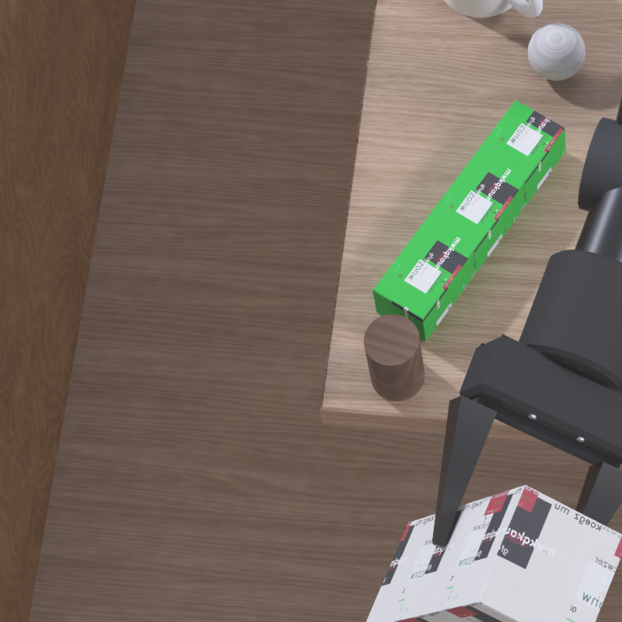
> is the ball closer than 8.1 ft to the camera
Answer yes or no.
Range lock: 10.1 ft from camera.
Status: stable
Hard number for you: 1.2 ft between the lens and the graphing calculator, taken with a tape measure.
no
